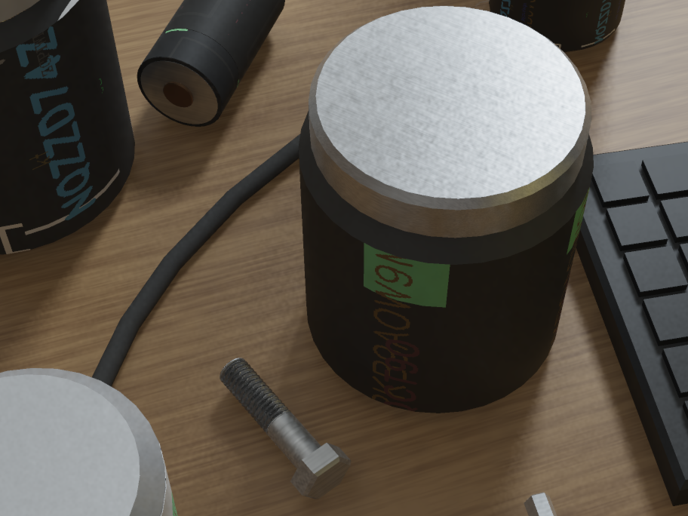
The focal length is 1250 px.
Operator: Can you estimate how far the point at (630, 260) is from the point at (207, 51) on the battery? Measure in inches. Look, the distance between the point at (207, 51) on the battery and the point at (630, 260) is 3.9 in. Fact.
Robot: 3.9 in
